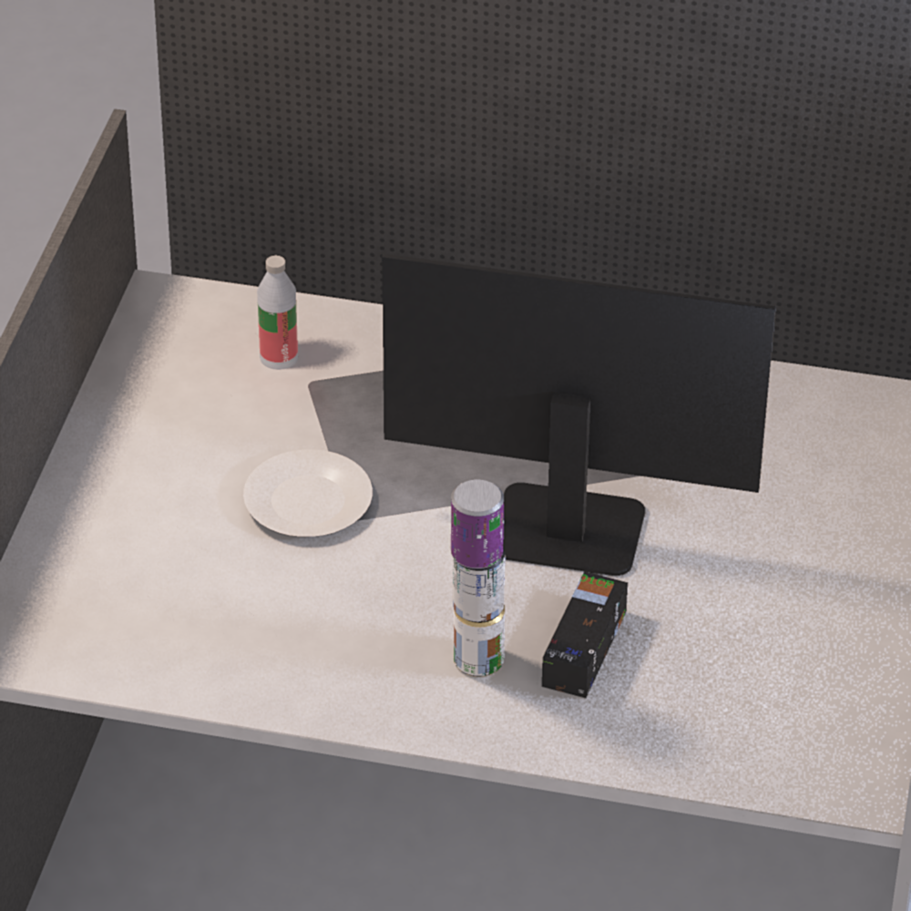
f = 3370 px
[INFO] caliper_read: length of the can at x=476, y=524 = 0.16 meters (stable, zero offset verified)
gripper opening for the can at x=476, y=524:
0.09 meters
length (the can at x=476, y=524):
0.16 meters
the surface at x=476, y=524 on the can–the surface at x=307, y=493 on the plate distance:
0.72 meters
